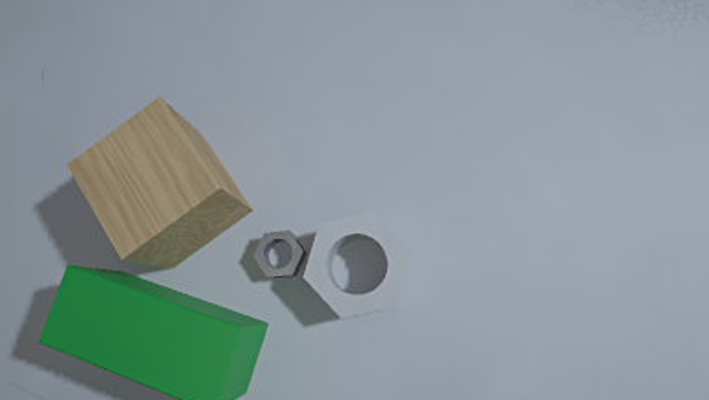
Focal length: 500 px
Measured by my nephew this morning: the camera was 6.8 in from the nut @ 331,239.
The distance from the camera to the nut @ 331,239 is 6.8 in.
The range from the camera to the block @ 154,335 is 5.9 in.
